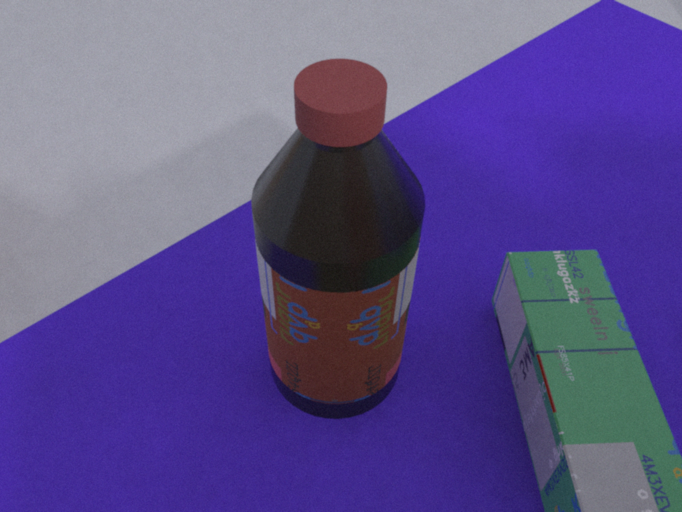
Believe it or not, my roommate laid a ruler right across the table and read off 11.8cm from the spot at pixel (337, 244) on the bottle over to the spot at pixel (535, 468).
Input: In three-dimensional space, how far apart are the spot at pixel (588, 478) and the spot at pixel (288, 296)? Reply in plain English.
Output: It comes to 10.6cm.
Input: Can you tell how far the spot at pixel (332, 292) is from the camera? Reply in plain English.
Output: The depth is 19cm.
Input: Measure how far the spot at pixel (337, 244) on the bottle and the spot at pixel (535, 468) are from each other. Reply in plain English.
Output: From what you told me, 11.8cm.
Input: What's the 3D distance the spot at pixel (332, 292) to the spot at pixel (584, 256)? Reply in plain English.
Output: It comes to 11.9cm.
